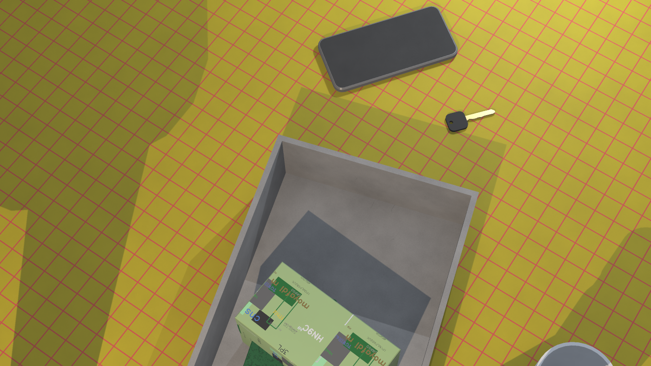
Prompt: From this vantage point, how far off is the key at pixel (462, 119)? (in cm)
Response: 102.9

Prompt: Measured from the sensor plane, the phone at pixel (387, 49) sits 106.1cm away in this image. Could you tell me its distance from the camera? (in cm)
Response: 106.1

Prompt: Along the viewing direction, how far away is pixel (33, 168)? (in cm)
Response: 101.5

